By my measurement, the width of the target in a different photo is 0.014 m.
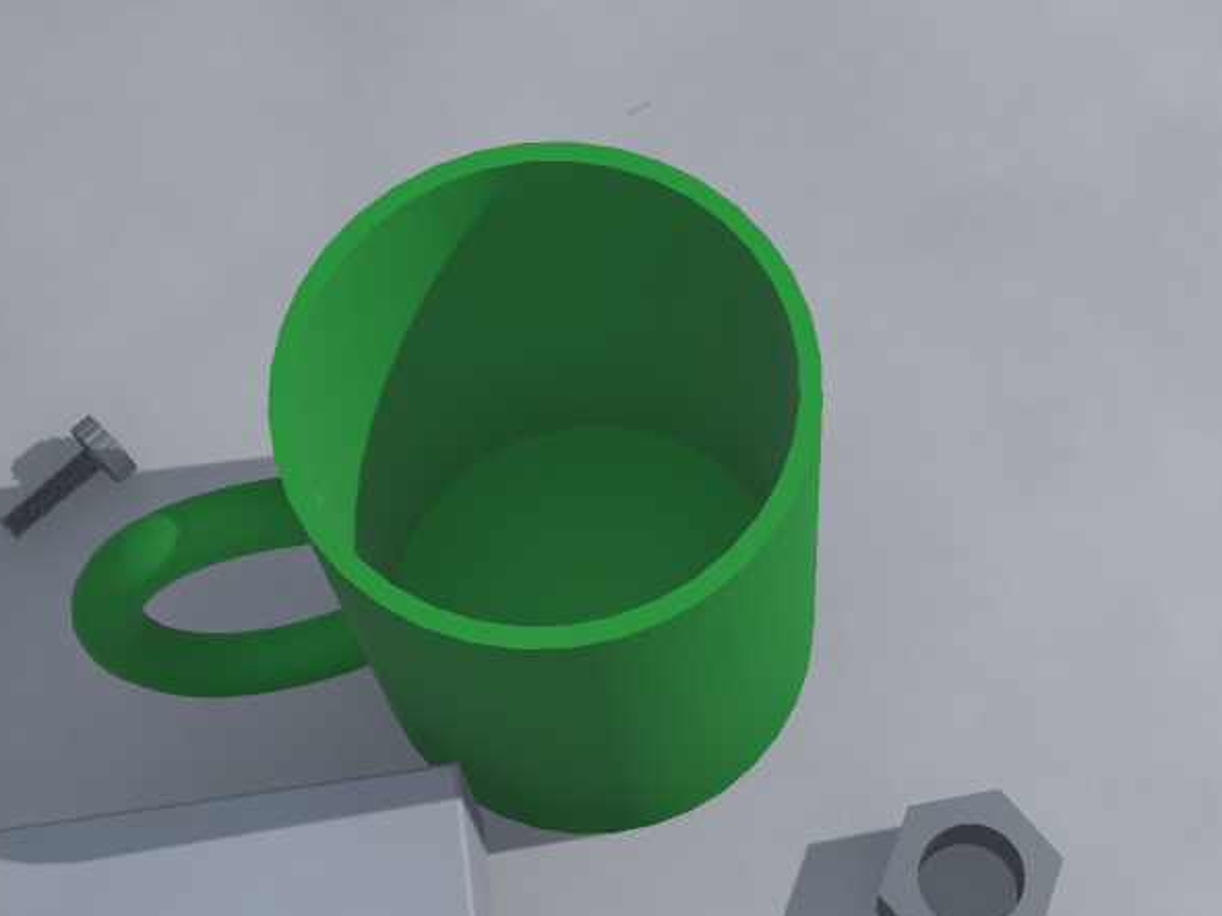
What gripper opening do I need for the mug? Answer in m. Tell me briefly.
I'd say 0.084 m.
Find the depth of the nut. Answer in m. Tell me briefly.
I'd estimate 0.408 m.
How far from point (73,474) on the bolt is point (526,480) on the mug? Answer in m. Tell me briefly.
It comes to 0.075 m.
